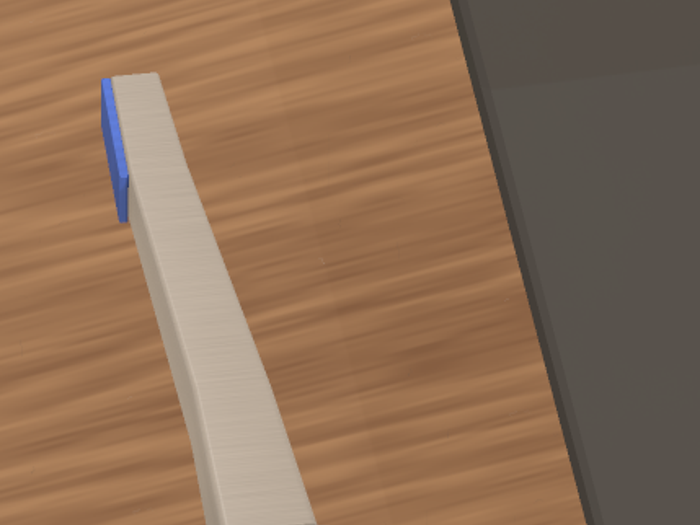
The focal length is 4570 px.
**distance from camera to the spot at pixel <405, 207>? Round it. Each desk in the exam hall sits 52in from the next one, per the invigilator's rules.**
70in

